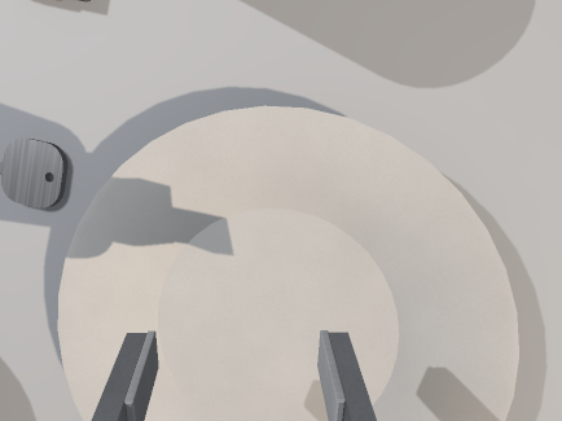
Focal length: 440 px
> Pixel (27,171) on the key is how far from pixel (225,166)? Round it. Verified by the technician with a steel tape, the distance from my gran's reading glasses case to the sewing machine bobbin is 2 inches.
3 inches
